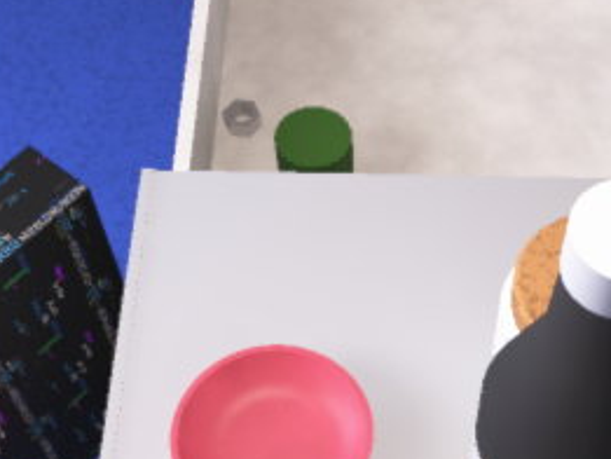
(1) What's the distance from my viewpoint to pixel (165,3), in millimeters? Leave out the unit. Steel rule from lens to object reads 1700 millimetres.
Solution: 1700
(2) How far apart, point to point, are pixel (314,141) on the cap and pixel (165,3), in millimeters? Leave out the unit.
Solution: 855
